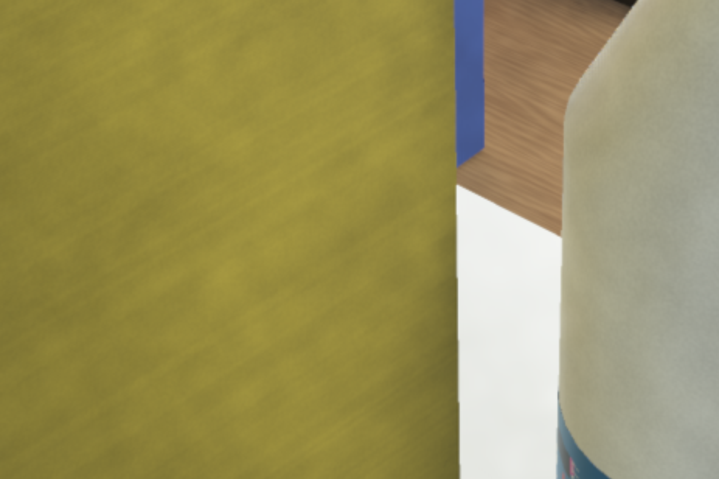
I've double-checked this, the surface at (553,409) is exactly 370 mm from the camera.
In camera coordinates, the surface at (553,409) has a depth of 370 mm.
